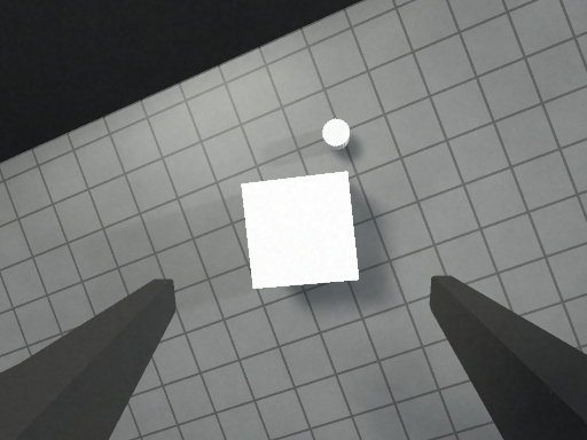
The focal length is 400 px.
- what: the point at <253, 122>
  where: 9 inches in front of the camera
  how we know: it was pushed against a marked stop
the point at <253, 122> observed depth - 9 inches.
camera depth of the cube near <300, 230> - 7 inches.
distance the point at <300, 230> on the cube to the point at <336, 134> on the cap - 2 inches.
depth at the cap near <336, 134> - 8 inches.
